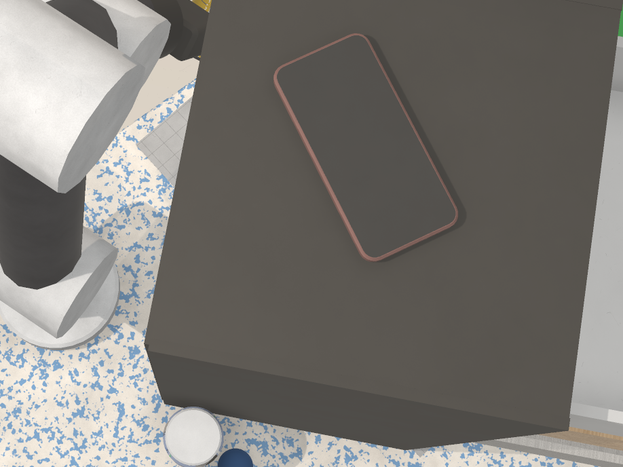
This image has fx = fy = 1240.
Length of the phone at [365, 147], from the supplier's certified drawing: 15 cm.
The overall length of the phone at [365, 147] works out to 15 cm.
